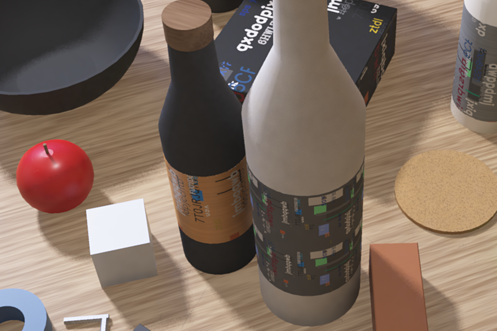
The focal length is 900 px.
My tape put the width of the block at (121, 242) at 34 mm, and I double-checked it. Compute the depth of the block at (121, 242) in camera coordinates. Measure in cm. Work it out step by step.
Physical span = 3.4 cm (given)
Edge pixels: (90, 249), (151, 237)
Apparent span = sqrt((151 - 90)^2 + (249 - 237)^2) = 62 px
Distance = focal length * physical span / apparent span = 900 * 3.4 / 62 = 49.4 cm
